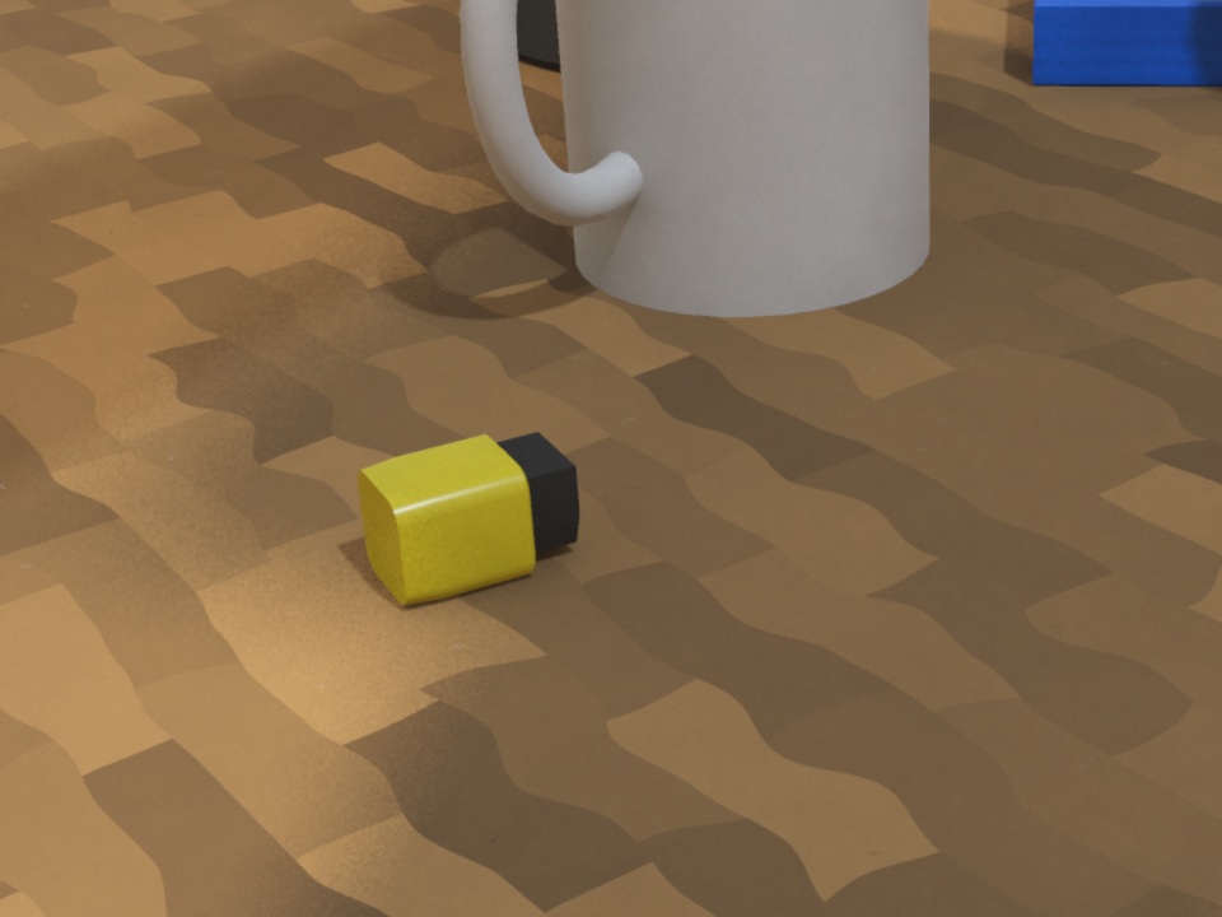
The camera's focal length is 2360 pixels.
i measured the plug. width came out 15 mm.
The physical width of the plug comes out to 15 mm.
